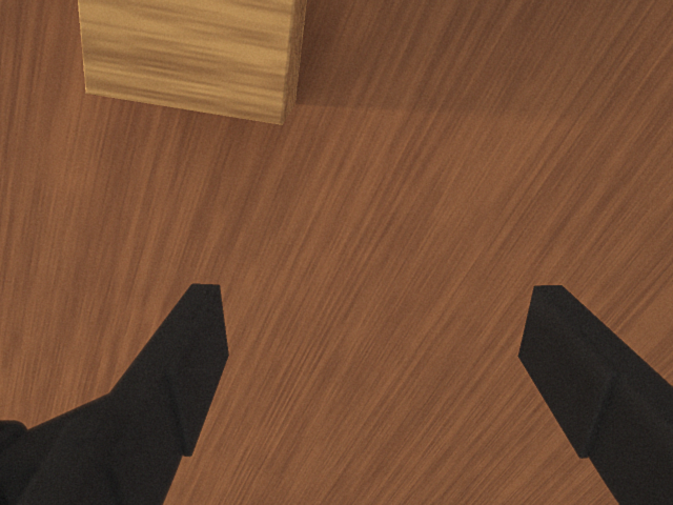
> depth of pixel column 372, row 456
28.7 centimeters
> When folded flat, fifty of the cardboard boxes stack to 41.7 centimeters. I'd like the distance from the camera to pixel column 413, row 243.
22 centimeters
